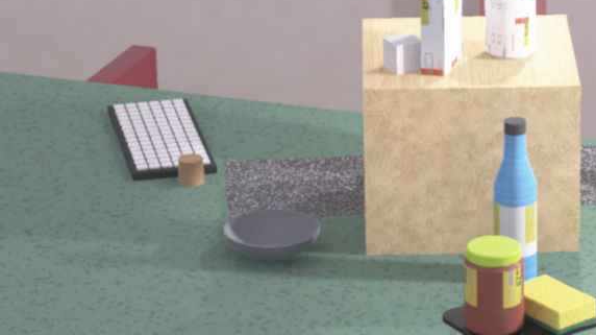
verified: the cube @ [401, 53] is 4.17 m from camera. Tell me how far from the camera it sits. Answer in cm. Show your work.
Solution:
Depth = 417.0 cm (from the question)
Answer: 417.0 cm
